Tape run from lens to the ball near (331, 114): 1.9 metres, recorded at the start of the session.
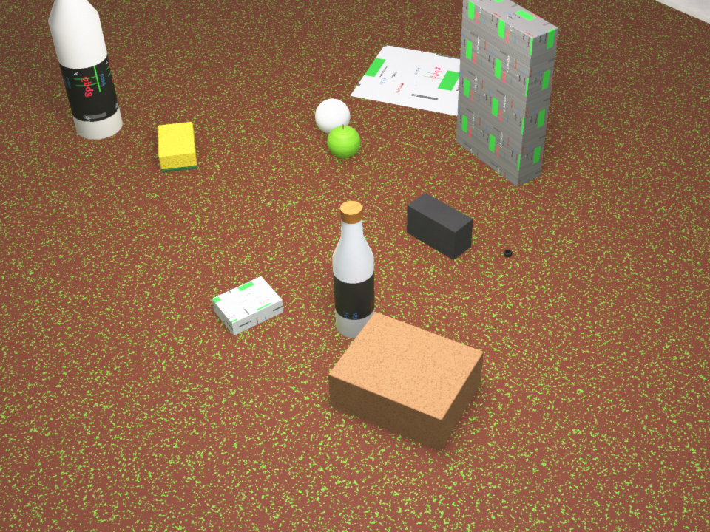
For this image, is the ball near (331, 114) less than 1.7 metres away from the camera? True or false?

False.

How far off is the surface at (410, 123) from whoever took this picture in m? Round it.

2 metres.

